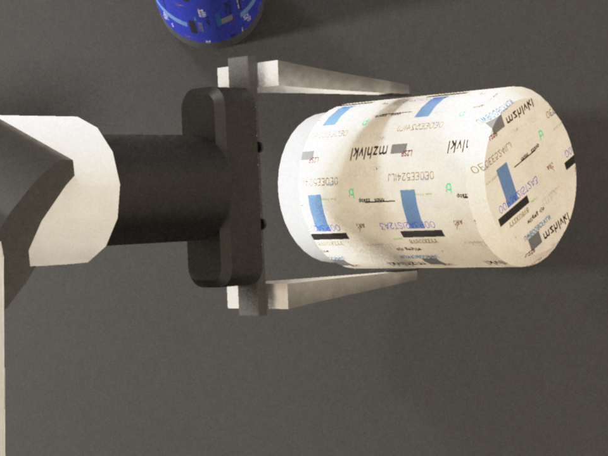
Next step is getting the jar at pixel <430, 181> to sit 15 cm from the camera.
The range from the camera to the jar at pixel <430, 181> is 76 cm.
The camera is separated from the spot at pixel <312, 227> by 82 cm.
